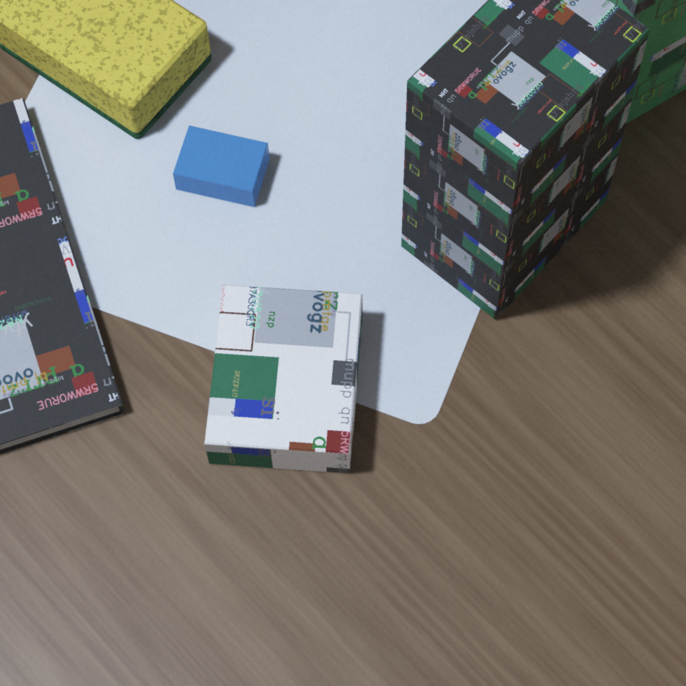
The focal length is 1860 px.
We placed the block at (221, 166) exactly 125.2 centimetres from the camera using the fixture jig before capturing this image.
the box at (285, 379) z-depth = 117.4 centimetres
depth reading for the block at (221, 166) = 125.2 centimetres
